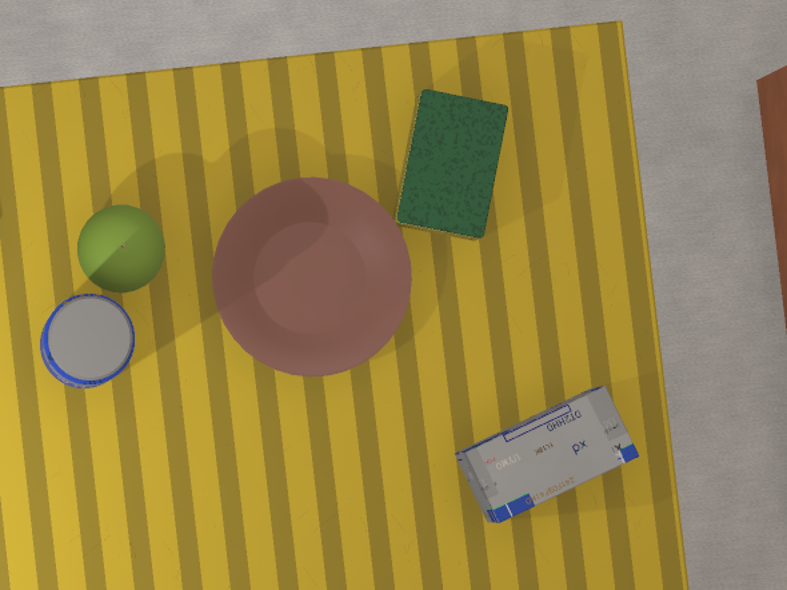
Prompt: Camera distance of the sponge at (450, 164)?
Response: roughly 324 cm

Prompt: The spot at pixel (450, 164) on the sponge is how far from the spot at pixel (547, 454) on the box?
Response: roughly 25 cm

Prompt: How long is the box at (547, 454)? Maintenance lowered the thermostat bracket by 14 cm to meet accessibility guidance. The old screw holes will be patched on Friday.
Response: roughly 13 cm

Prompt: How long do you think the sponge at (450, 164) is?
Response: roughly 11 cm

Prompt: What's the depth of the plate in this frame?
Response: roughly 327 cm

